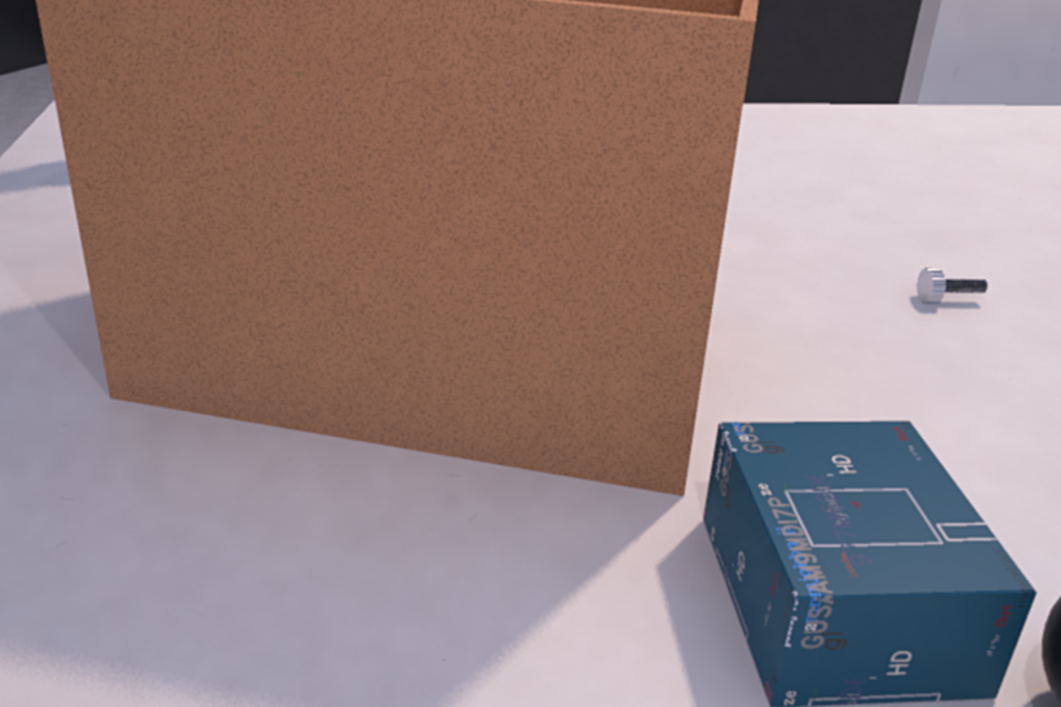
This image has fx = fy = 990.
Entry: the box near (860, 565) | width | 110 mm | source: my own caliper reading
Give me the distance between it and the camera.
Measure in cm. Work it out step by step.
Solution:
Physical span ≈ 11.0 cm (from the question)
Opposite edges: (719, 566), (1009, 554)
Span in pixels = sqrt((1009 - 719)^2 + (566 - 554)^2) = 290 px
Depth = focal length * physical span / span in pixels = 990 * 11.0 / 290 = 37.6 cm
